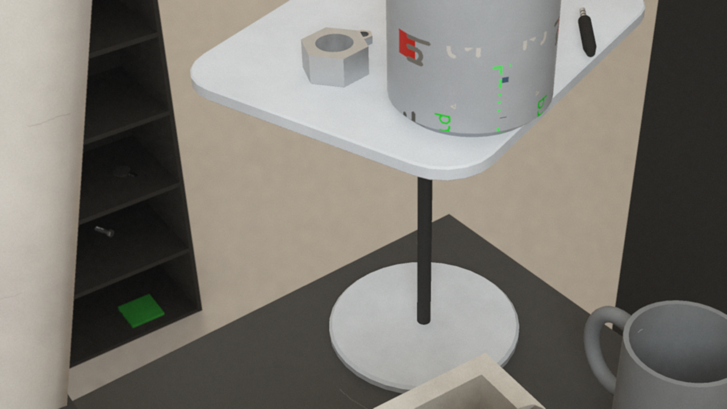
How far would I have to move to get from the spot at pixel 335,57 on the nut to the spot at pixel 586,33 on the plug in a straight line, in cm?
Somewhere around 14.2 cm.
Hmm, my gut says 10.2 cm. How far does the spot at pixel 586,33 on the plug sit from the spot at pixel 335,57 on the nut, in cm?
~14.2 cm
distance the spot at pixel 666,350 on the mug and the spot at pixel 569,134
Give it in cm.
Looks like 184.6 cm.
